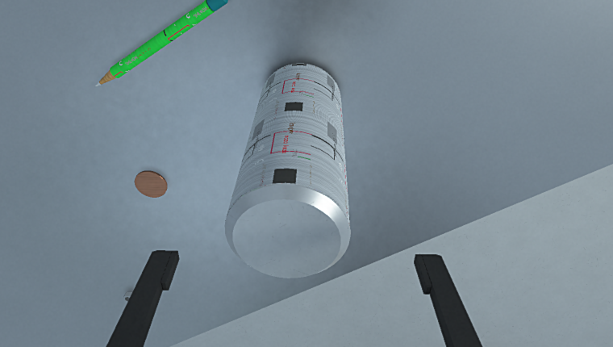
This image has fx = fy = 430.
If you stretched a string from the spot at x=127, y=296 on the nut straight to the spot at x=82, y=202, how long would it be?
About 11.3 centimetres
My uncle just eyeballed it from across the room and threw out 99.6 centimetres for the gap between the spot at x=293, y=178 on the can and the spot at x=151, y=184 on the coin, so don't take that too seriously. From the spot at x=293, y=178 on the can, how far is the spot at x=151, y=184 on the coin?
About 19.9 centimetres
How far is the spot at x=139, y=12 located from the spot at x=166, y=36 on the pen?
About 2.3 centimetres
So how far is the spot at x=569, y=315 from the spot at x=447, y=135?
About 142.4 centimetres
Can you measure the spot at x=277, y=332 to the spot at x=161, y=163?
About 133.6 centimetres
